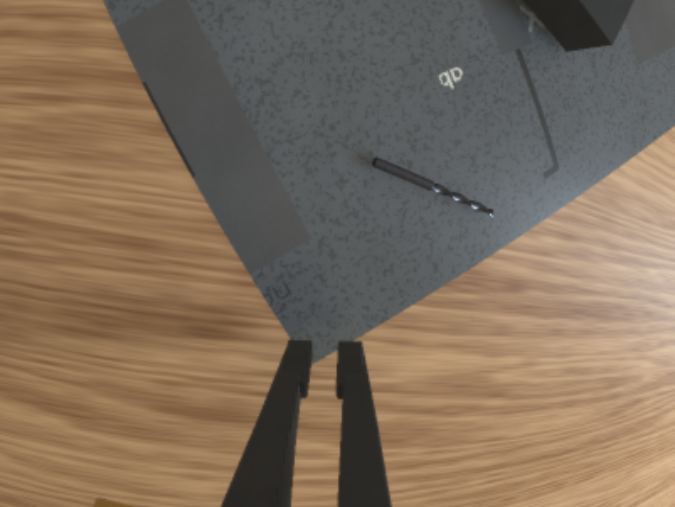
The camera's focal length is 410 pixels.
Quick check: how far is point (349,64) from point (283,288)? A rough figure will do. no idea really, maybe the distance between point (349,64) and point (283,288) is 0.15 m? 0.08 m
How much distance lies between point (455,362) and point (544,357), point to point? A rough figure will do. 0.05 m
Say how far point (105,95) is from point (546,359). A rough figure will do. 0.22 m
